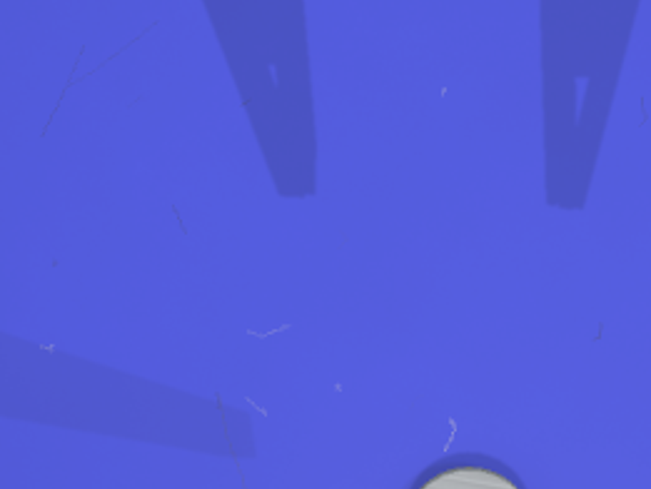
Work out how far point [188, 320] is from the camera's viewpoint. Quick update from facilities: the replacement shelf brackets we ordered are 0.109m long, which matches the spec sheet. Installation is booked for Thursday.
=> 0.147m
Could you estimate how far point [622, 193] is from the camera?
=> 0.135m
